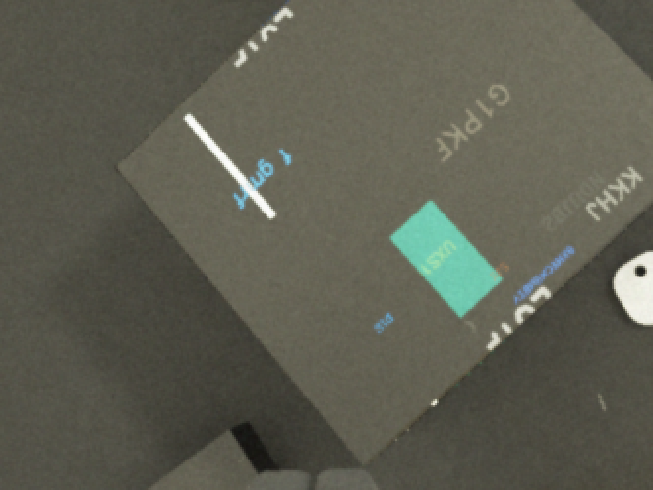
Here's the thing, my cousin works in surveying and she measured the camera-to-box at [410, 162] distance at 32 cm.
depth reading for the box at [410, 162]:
32 cm
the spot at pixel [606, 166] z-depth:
30.1 cm
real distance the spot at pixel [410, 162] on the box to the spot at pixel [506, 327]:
6.6 cm
